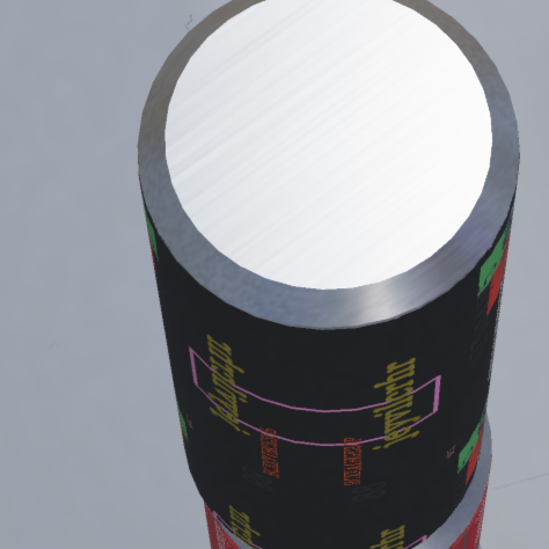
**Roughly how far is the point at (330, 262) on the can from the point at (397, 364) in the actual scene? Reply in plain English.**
As the crow flies, the point at (330, 262) on the can to the point at (397, 364) is 2.7cm.

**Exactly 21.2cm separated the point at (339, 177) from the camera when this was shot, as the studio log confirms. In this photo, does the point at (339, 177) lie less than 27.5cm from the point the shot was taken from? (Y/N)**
Y.

